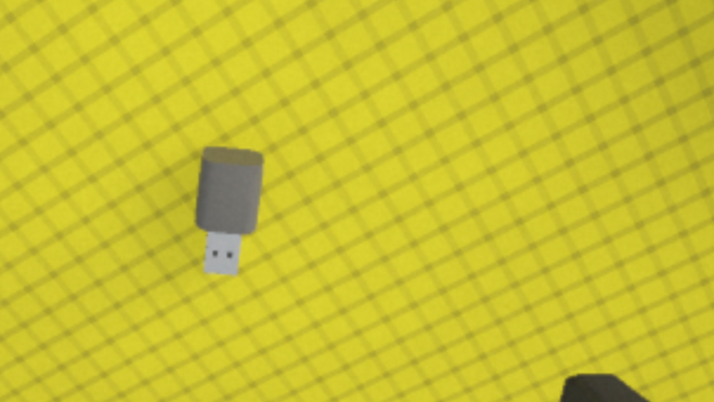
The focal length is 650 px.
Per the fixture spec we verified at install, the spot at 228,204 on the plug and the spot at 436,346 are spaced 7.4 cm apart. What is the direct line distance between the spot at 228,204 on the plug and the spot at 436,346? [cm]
7.4 cm
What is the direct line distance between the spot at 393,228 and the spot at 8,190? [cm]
9.6 cm
